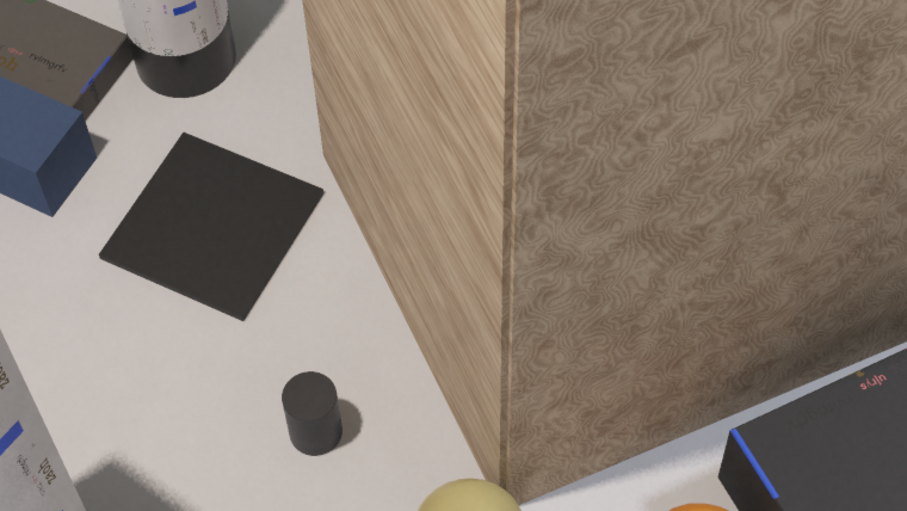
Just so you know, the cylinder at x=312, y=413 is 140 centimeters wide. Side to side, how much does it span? 140 centimeters can't be right. It looks like about 2.7 centimeters.
